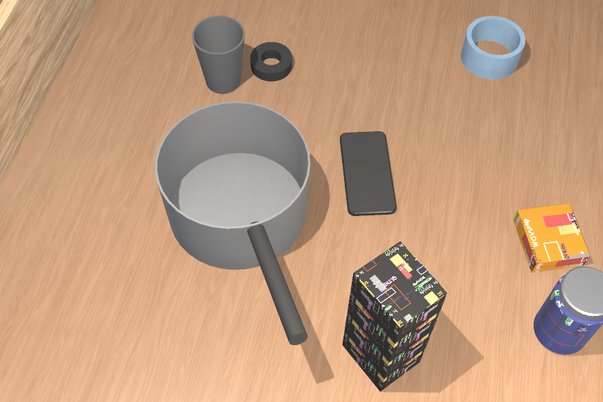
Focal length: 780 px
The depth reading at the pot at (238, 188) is 1115 millimetres.
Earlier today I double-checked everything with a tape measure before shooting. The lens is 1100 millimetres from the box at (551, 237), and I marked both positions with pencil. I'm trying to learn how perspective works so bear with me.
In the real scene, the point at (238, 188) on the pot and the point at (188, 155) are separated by 88 millimetres, point to point.
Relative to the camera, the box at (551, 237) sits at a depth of 1100 millimetres.
